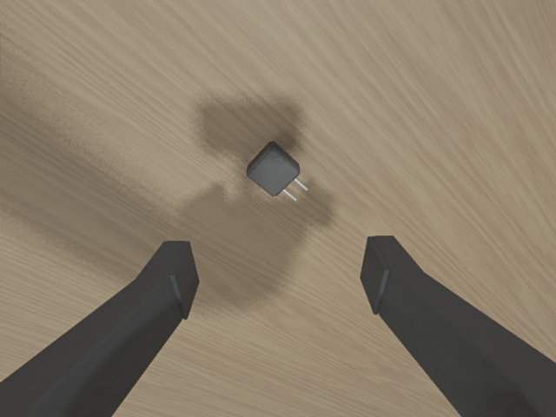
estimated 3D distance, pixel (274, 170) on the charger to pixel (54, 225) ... 0.21 m
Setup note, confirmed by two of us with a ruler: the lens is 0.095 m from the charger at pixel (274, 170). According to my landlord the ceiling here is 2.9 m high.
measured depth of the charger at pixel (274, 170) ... 0.095 m
